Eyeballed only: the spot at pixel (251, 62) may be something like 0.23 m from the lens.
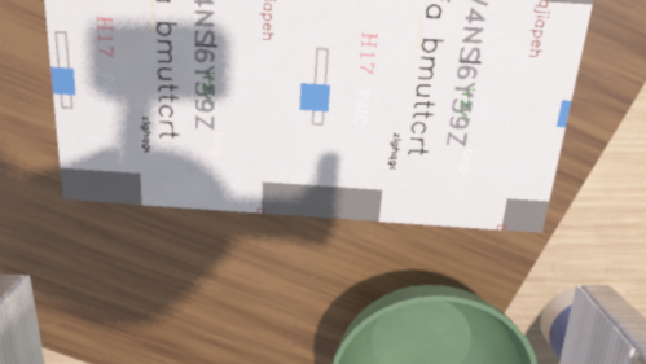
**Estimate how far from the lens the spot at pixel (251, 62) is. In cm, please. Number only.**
30.7

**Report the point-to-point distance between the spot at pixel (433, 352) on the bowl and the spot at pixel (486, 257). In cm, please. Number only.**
7.5

